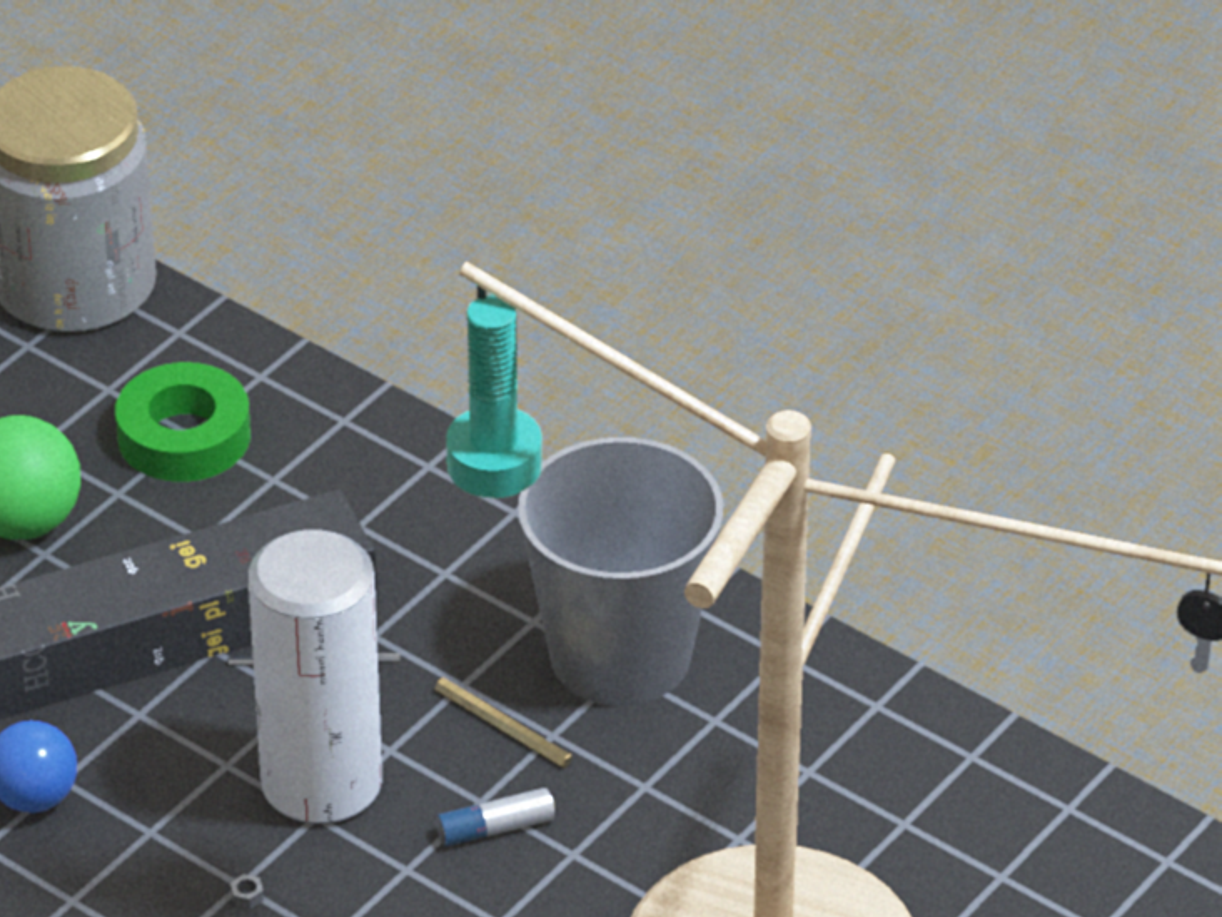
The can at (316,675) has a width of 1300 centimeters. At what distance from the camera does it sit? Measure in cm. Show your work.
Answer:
1300 centimeters can't be right, so I'll go by the picture.
Real size ≈ 5.1 cm
Edge pixels: (255, 679), (375, 673)
Size in the image = √((375 − 255)² + (679 − 673)²) = 120 px
Focal length ≈ 5530 px
Distance = focal length × real size / size in the image = 5530 × 5.1 / 120 = 235.0 cm
